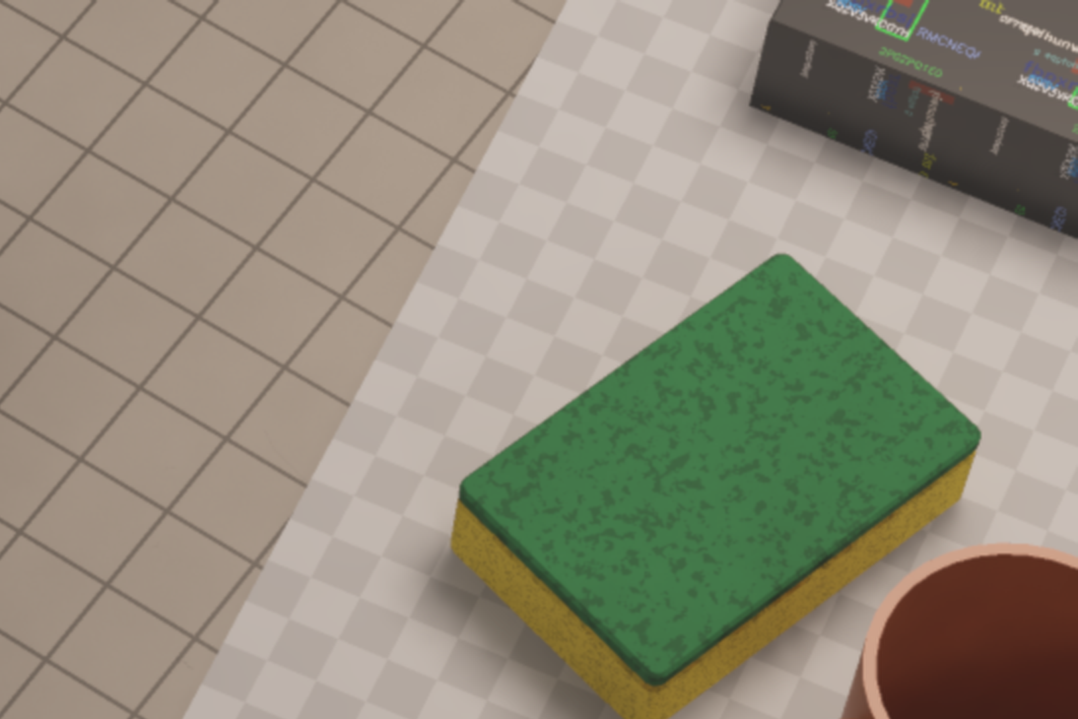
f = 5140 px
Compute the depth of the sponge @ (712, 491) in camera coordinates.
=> 1.29 meters
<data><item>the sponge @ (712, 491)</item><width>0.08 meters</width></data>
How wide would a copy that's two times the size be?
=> 0.16 meters
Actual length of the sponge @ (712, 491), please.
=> 0.12 meters
